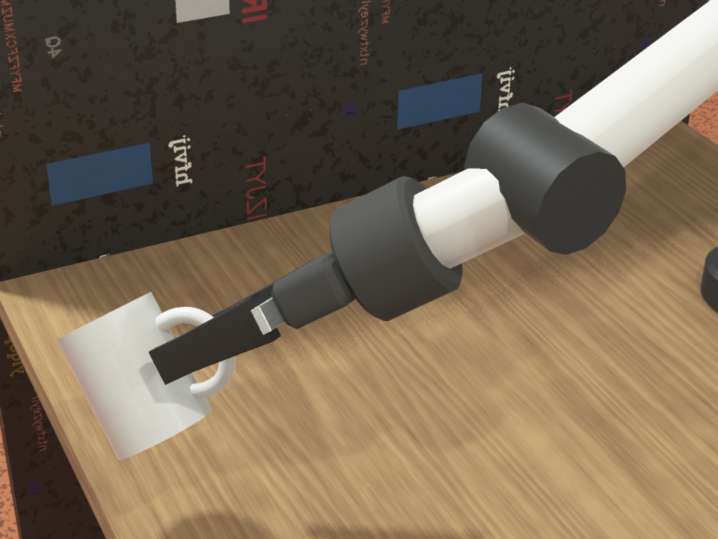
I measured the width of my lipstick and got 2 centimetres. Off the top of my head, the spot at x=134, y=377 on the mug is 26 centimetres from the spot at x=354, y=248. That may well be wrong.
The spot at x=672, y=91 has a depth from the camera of 78 centimetres.
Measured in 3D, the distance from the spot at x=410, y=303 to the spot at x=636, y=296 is 42.2 centimetres.
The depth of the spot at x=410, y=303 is 76.7 centimetres.
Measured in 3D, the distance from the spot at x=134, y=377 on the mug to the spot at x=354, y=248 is 16.5 centimetres.
